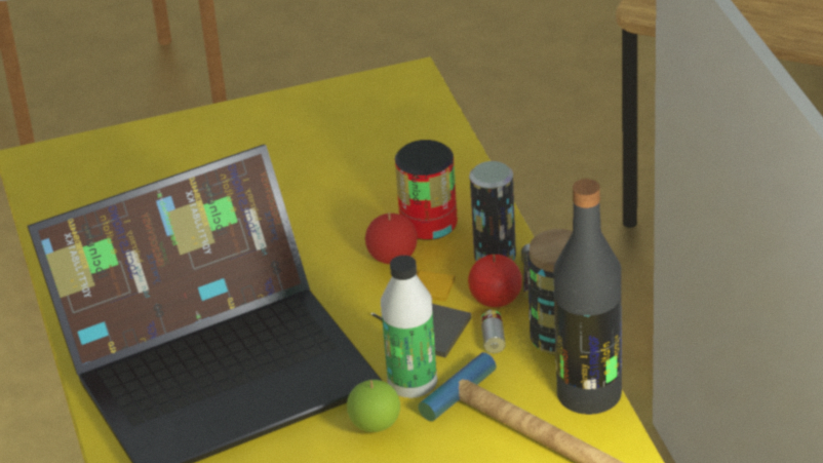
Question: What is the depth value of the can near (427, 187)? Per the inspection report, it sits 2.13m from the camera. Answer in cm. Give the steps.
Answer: Depth = 213.0 cm (your figure)
So the depth is 213.0 cm.
